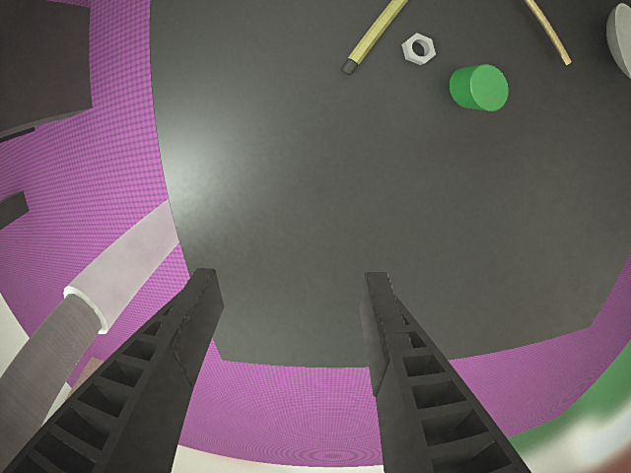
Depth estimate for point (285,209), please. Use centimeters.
20.8 centimeters

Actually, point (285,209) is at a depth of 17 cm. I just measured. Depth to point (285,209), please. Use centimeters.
17 centimeters

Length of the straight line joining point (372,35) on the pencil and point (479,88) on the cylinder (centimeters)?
6.2 centimeters

